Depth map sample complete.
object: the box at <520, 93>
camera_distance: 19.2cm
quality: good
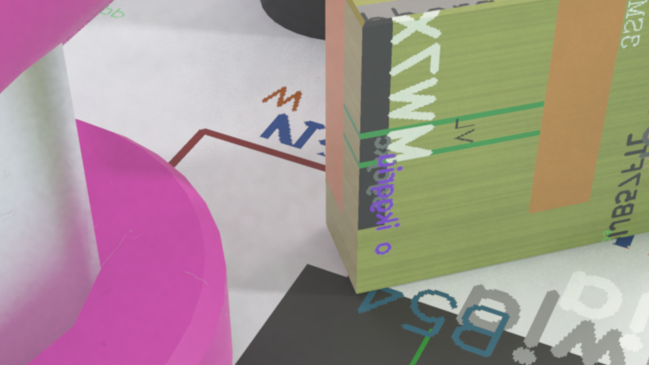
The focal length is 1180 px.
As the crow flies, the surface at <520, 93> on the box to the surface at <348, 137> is 2.9cm.
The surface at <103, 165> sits 19.8cm from the camera.
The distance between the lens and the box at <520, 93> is 19.2cm.
